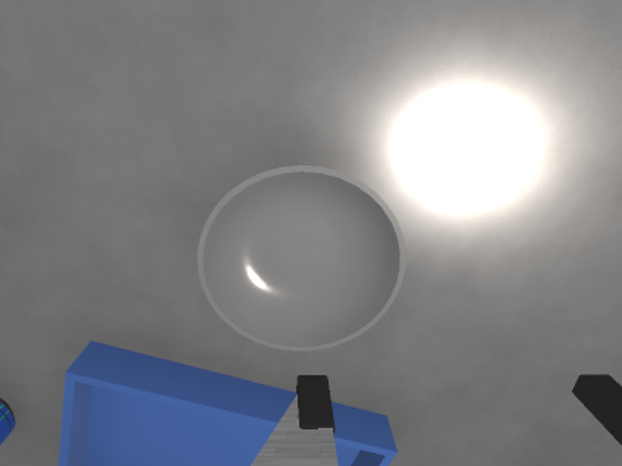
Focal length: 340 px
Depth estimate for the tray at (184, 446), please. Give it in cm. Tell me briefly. Maybe 26.7 cm.
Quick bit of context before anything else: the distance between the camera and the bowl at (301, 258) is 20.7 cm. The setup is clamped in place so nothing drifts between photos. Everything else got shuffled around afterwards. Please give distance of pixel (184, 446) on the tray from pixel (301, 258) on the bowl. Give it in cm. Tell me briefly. Straight line: 19.5 cm.
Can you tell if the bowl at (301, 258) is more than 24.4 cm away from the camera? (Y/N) N
